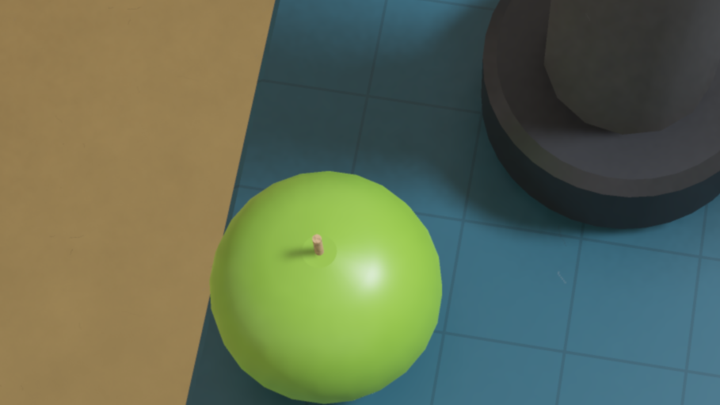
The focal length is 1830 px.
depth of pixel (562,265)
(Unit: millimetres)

565 millimetres.

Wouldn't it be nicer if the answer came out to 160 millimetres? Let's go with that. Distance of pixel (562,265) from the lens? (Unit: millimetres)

565 millimetres.

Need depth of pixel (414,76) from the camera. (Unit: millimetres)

590 millimetres.

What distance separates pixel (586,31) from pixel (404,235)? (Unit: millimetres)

77 millimetres.

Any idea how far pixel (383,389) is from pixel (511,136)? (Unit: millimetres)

86 millimetres.

